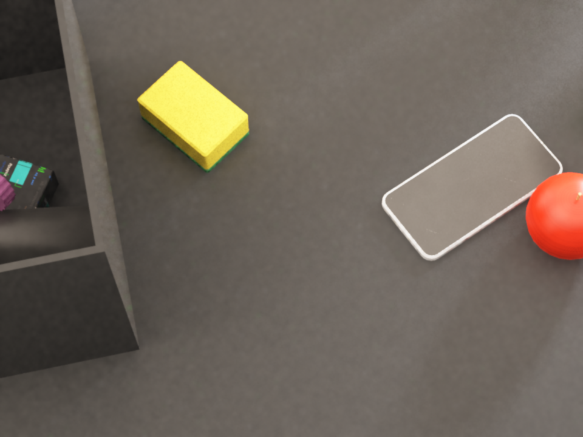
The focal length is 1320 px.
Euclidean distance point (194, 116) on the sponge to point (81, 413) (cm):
28.5
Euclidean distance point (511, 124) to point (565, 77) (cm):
7.8
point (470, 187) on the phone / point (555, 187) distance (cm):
9
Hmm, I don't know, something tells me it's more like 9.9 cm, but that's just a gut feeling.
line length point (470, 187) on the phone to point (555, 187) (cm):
9
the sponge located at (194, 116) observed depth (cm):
120.6
